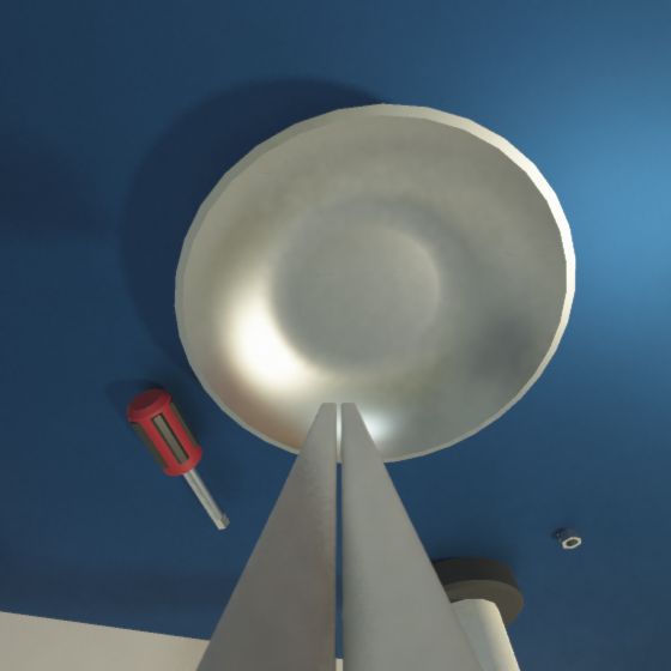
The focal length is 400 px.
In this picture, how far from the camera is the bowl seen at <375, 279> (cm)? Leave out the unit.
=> 18
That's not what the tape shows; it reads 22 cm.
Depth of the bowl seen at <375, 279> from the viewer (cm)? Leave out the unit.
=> 22
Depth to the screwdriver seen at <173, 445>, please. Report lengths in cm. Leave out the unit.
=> 24.9
